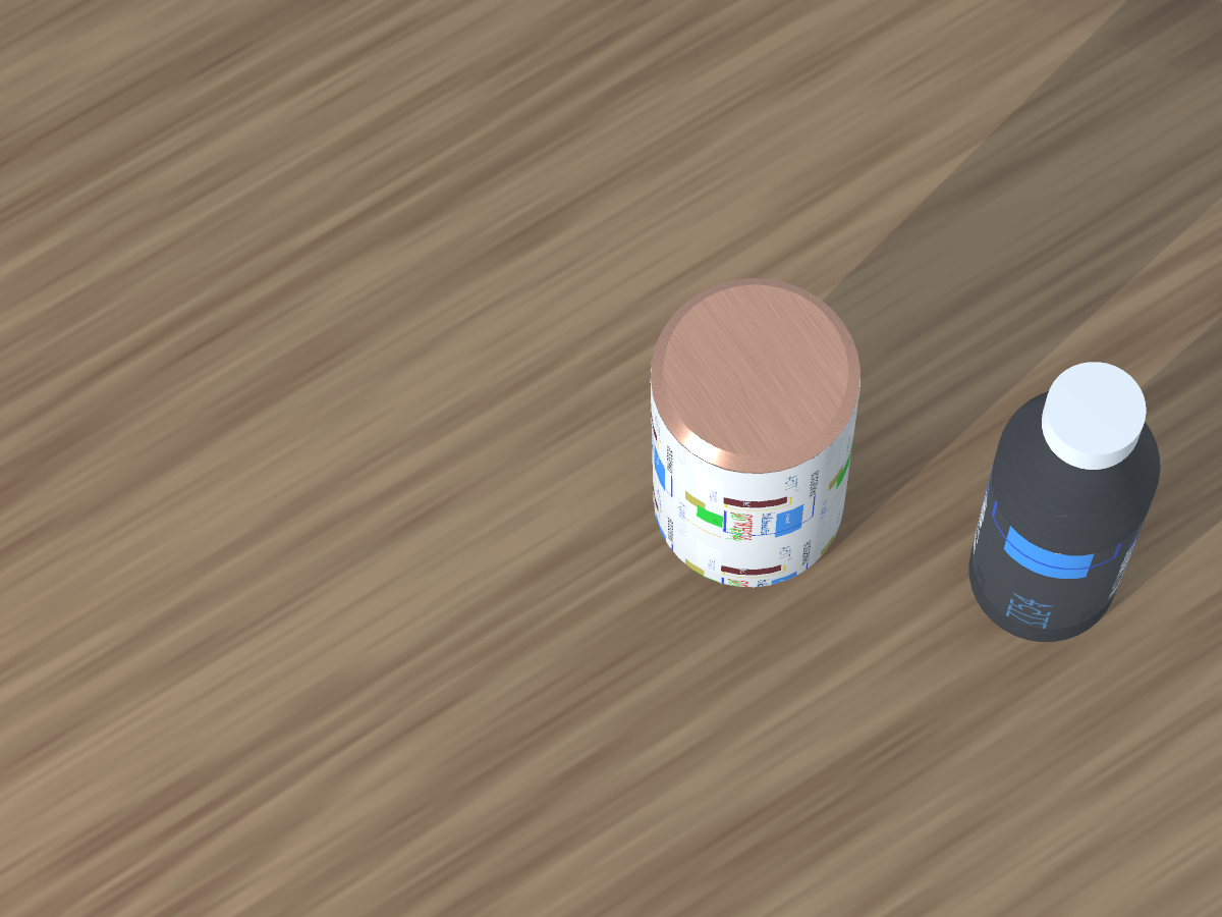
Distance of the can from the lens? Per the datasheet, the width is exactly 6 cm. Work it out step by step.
True span = 6.0 cm (from the question)
Edges: (652, 433), (853, 433)
Span in the image = 853 - 652 = 201 px
Focal length ~ 3270 px
Depth = focal length * true span / span in the image = 3270 * 6.0 / 201 = 97.6 cm
